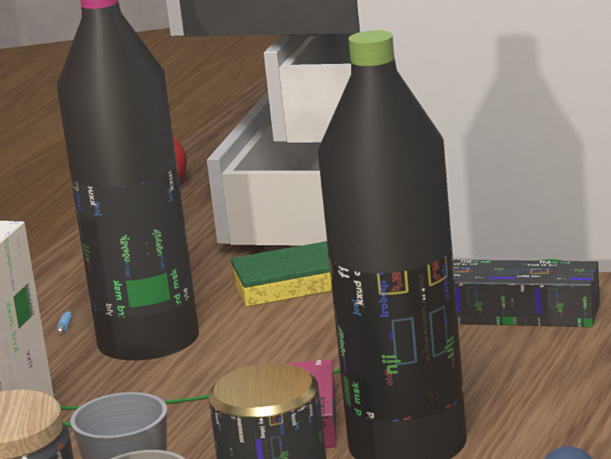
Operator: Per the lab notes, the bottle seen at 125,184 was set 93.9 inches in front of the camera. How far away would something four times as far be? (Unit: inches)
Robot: Going by the figure you gave, it's 375.6 inches.
